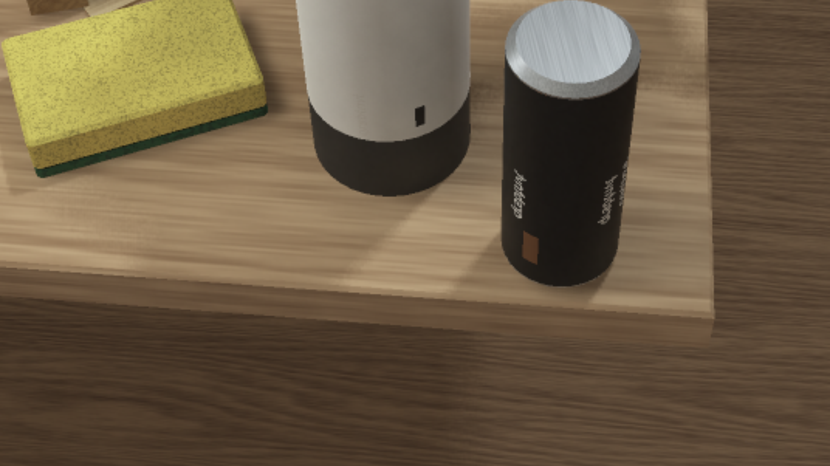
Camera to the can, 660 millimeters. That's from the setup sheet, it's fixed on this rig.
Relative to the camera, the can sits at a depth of 660 millimeters.
